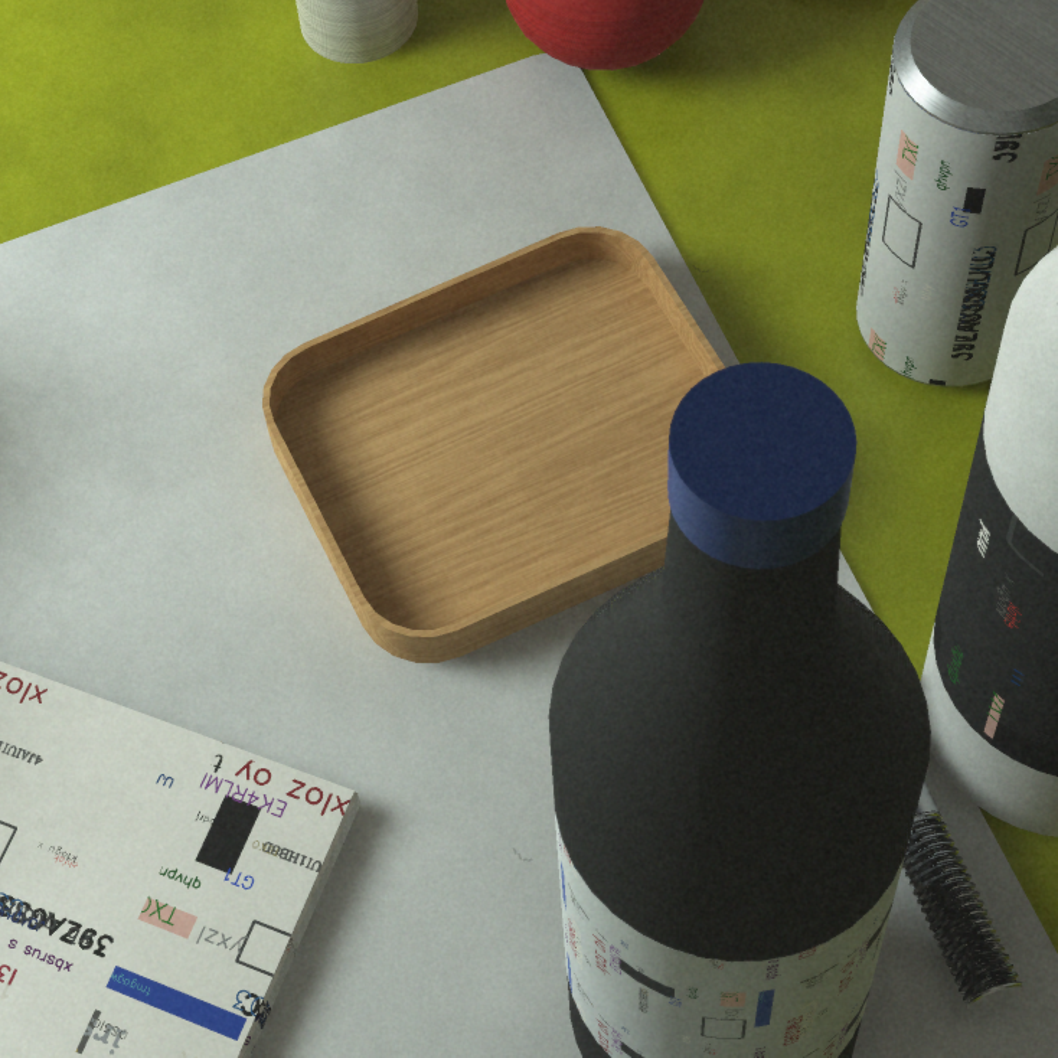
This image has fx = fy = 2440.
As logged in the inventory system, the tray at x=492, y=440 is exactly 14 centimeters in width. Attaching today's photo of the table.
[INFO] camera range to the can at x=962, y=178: 67.5 centimeters
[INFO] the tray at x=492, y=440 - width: 14 centimeters
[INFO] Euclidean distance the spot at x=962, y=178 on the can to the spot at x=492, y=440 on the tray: 17.4 centimeters
